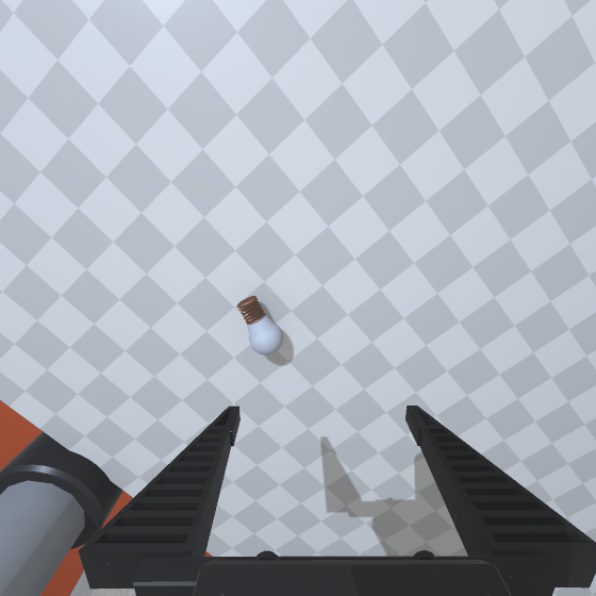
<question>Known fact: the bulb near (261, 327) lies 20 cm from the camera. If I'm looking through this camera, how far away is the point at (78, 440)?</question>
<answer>approximately 25 cm</answer>
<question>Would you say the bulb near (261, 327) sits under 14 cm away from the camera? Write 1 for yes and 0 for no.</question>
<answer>0</answer>
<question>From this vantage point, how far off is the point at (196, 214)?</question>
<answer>approximately 20 cm</answer>
